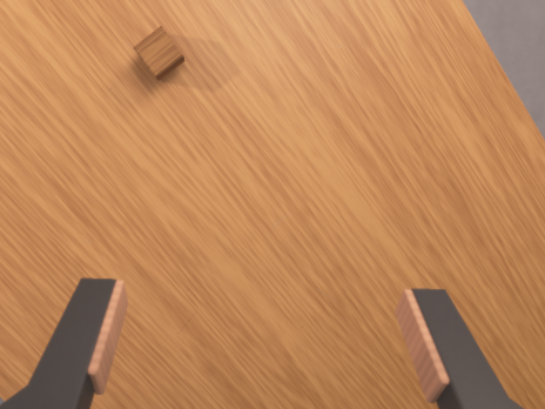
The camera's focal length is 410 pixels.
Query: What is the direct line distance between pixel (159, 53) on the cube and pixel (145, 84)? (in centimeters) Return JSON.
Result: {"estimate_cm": 3.4}
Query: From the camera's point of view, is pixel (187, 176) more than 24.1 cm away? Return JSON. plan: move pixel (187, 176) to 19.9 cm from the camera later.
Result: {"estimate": true}
